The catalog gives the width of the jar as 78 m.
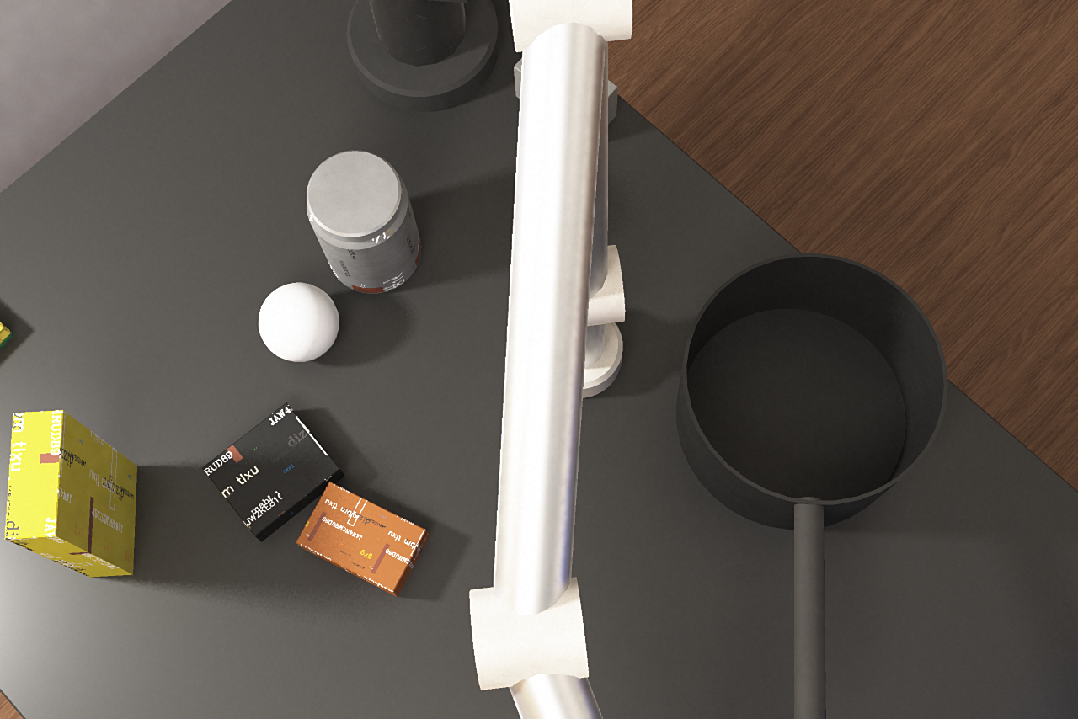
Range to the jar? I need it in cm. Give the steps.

78 m can't be right, so I'll go by the picture.
True size ≈ 7.8 cm
Edges: (317, 237), (410, 206)
Apparent size = sqrt((410 - 317)^2 + (237 - 206)^2) = 98 px
Focal length ≈ 1360 px
Depth = focal length * true size / apparent size = 1360 * 7.8 / 98 = 108.2 cm
